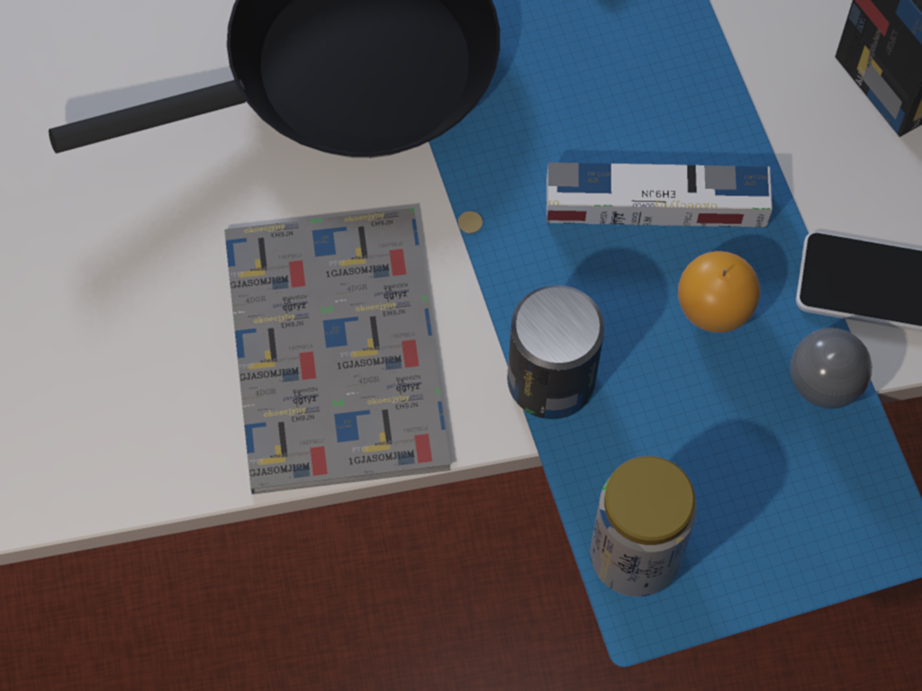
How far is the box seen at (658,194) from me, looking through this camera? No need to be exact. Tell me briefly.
The box seen at (658,194) sits 1.9 m from the camera.

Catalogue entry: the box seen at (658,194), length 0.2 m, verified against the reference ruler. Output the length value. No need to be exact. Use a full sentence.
The true length of the box seen at (658,194), not its pixel size, is 0.2 m.

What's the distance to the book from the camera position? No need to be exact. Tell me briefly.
The depth at the book is 1.9 m.

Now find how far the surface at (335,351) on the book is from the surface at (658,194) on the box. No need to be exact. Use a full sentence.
A straight line from the surface at (658,194) on the box to the surface at (335,351) on the book would be 0.3 m long.

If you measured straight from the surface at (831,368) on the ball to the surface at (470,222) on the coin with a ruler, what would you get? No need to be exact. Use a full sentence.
Measured point to point, the surface at (831,368) on the ball and the surface at (470,222) on the coin are 0.4 m apart.

